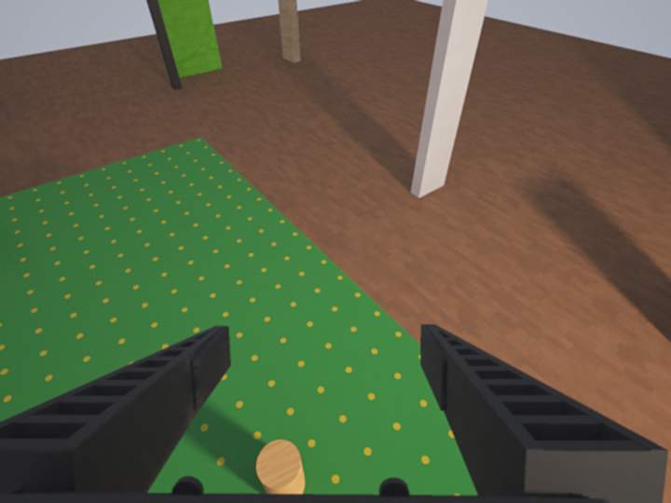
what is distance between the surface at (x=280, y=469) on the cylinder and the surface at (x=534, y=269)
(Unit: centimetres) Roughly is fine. 141 cm
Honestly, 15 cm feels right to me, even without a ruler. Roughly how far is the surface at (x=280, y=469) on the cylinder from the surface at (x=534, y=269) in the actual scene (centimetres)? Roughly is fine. 141 cm
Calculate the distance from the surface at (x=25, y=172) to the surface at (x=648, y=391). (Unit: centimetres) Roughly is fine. 280 cm
